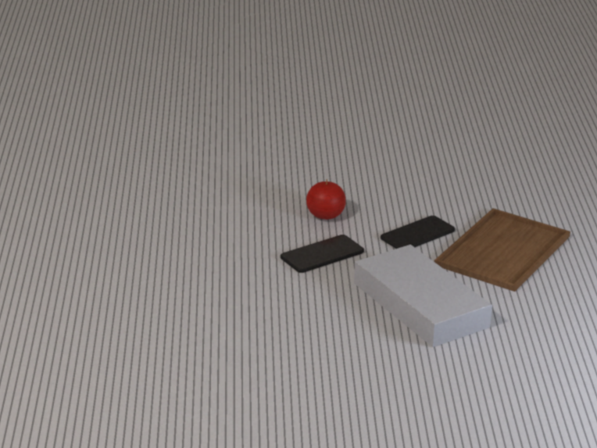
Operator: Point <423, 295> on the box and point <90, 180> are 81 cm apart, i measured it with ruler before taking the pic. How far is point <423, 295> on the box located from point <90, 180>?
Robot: 81 cm.
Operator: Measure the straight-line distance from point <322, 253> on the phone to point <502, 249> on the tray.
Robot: 34 cm.
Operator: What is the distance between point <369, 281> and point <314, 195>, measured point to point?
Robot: 29 cm.
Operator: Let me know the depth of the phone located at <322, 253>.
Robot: 286 cm.
